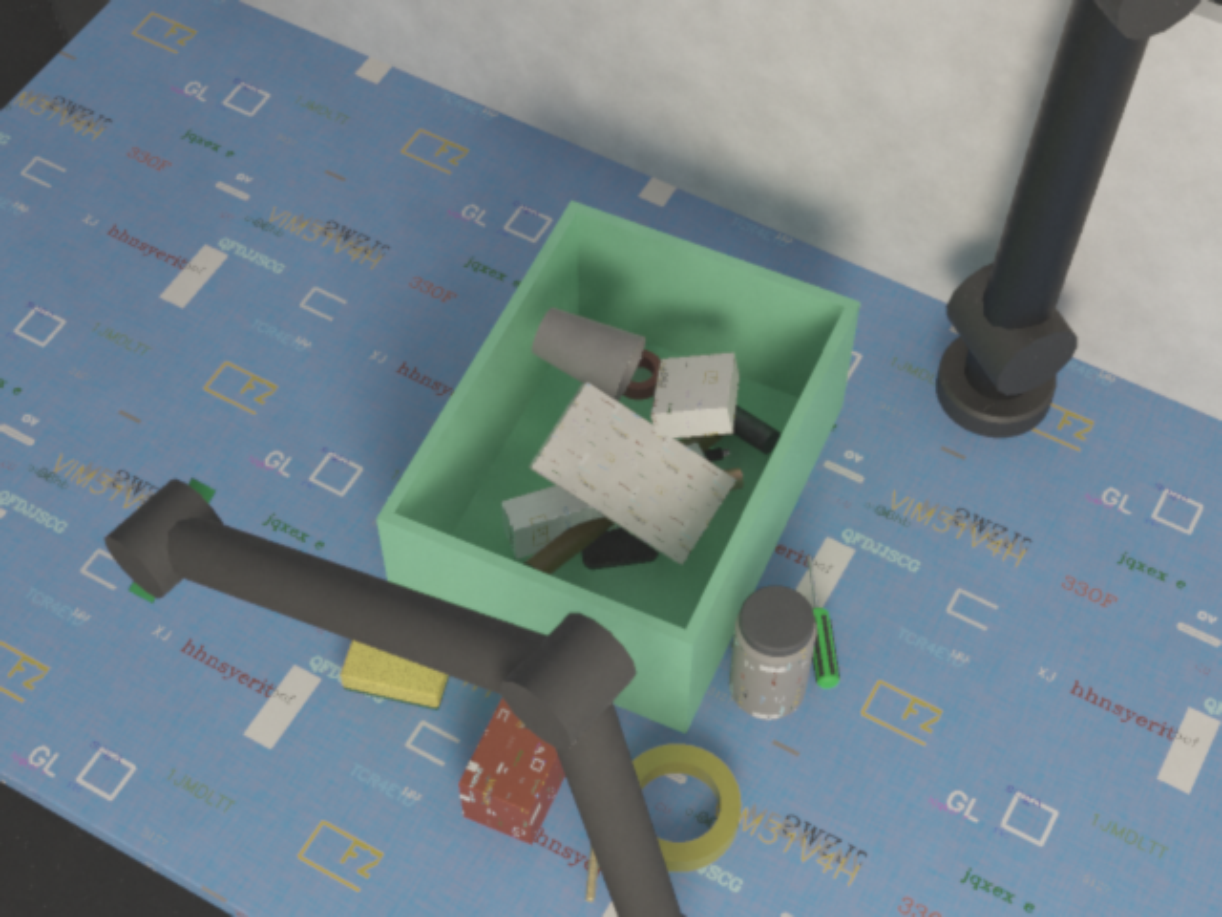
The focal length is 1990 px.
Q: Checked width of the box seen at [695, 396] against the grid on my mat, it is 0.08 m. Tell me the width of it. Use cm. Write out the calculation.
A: True size = 8.0 cm (given)
There's nothing to calculate: the width is 8.0 cm.
